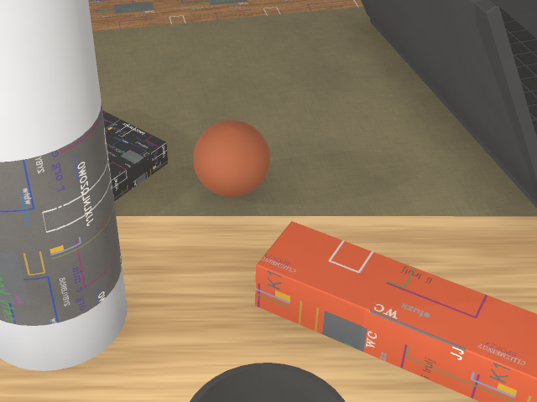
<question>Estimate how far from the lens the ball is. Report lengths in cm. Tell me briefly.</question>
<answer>Along the camera's viewing axis, the ball is 57.5 centimetres out.</answer>
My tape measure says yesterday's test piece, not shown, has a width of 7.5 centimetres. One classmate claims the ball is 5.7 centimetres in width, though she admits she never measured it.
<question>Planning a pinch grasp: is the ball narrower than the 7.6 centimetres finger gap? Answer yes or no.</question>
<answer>yes</answer>
